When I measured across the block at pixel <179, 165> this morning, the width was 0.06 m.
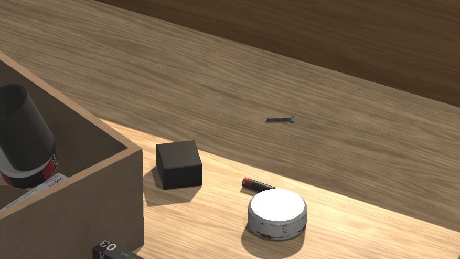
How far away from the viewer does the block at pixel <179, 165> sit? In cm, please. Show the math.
Actual size: about 6.0 cm (given)
Edges: (157, 167), (201, 162)
Size in pixels = sqrt((201 - 157)^2 + (167 - 162)^2) = 44 px
Focal length: about 2330 px
Distance = focal length * actual size / size in pixels = 2330 * 6.0 / 44 = 317.7 cm
